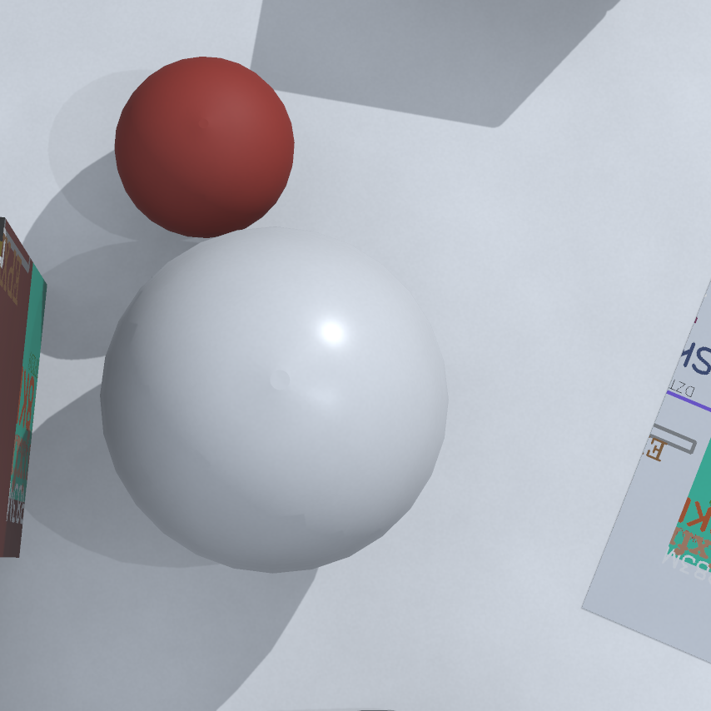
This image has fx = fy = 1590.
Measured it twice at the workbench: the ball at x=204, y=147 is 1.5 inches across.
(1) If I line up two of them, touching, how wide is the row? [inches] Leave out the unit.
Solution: 3
